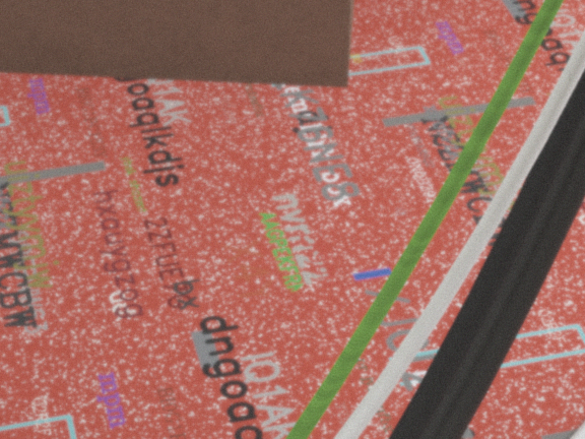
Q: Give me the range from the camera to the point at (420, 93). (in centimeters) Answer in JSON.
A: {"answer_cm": 73.7}
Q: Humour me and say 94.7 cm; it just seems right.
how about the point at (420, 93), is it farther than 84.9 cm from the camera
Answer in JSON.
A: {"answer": false}
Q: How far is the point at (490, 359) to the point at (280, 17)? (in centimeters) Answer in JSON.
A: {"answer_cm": 38.3}
